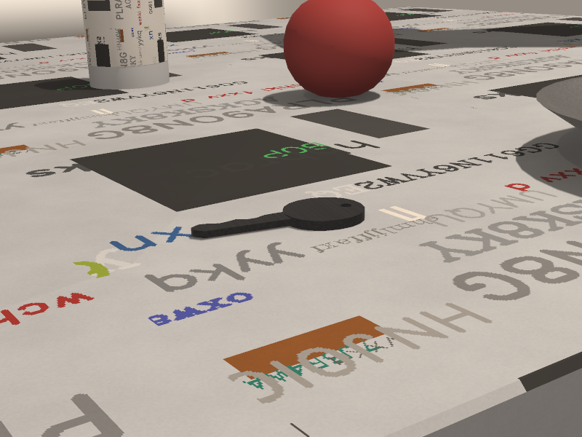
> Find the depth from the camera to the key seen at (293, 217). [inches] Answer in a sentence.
The key seen at (293, 217) is at a depth of 11.3 inches.
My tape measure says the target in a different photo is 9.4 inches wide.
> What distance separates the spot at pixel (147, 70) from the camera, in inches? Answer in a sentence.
The spot at pixel (147, 70) has a depth from the camera of 23.2 inches.
